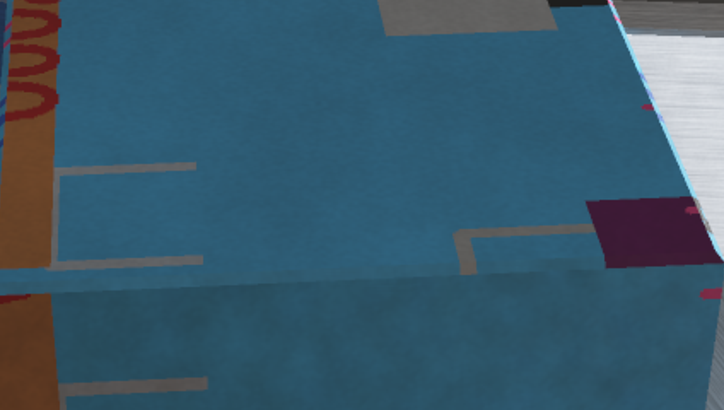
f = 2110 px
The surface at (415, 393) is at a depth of 19.3 centimetres.
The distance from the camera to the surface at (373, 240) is 19 centimetres.
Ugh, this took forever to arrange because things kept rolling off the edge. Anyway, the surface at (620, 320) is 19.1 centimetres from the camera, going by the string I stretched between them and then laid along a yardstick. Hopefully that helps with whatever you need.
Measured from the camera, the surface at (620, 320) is 19.1 centimetres away.
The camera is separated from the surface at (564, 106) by 21 centimetres.
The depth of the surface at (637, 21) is 43.5 centimetres.
